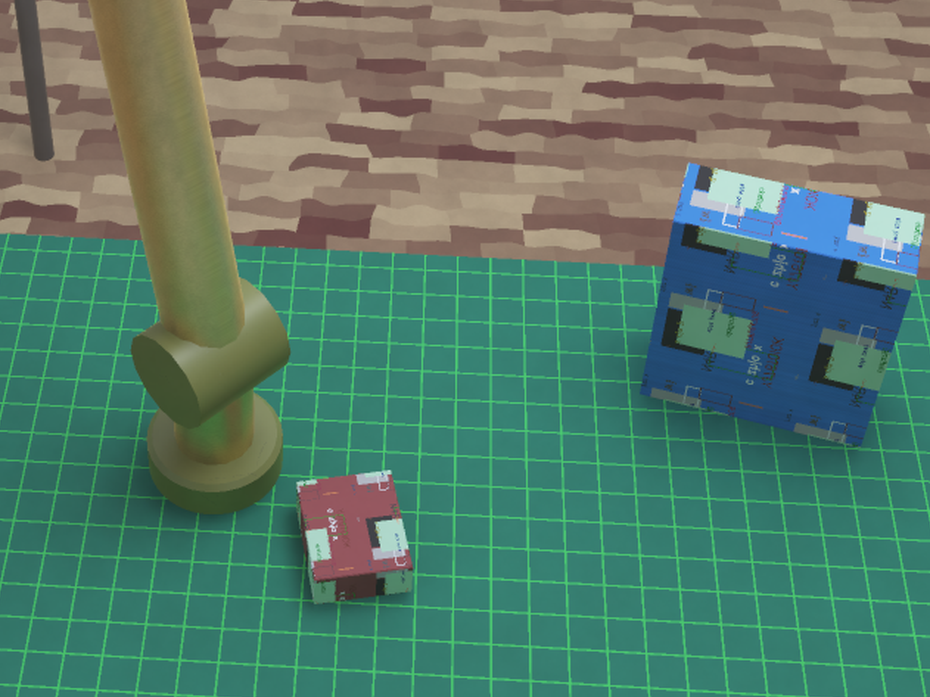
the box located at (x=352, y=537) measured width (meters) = 0.07
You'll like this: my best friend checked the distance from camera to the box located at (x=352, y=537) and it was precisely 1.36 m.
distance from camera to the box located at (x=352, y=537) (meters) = 1.36
